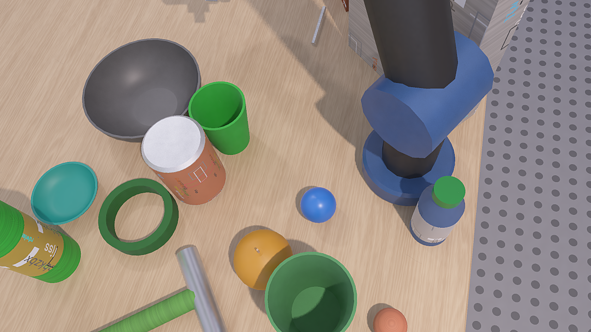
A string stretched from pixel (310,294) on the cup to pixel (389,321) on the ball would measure 4 inches.
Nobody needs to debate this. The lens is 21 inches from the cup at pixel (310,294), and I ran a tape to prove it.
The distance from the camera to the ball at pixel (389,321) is 19 inches.
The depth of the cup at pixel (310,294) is 21 inches.
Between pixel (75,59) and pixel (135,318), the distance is 17 inches.
